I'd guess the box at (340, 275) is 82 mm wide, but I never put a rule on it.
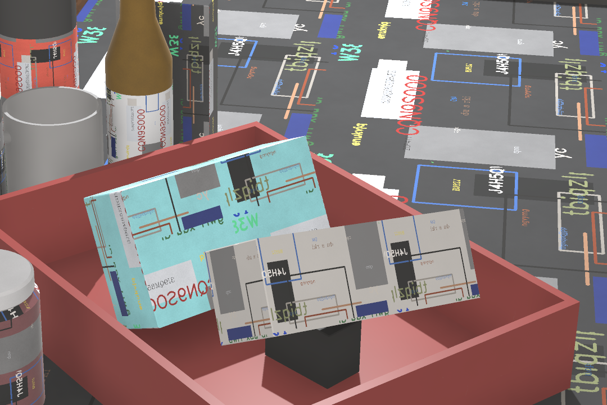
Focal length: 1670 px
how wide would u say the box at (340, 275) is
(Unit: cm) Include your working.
Distance from the camera ≈ 117.4 cm
Edges: (333, 227), (350, 322)
Apparent size = sqrt((350 - 333)^2 + (322 - 227)^2) = 97 px
Physical size = distance from the camera * apparent size / focal length = 117.4 * 97 / 1670 = 6.8 cm
